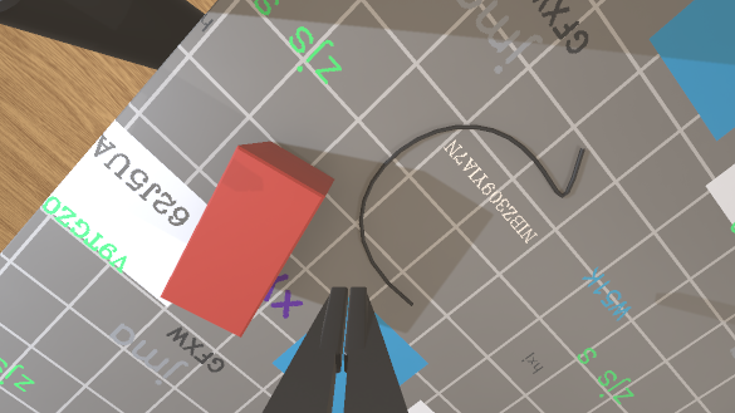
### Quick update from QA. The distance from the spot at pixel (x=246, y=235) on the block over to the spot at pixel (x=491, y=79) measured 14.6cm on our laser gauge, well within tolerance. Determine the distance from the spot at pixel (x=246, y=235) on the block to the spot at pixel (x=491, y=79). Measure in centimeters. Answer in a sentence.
The straight-line distance between the spot at pixel (x=246, y=235) on the block and the spot at pixel (x=491, y=79) is 14.6cm.

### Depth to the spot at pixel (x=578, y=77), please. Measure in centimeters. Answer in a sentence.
The range from the camera to the spot at pixel (x=578, y=77) is 16cm.

